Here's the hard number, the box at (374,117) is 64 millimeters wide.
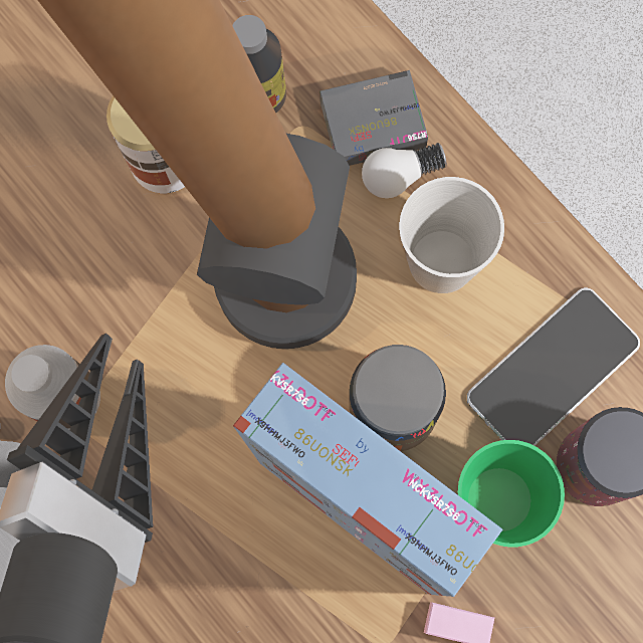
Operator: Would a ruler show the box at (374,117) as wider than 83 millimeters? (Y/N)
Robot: N
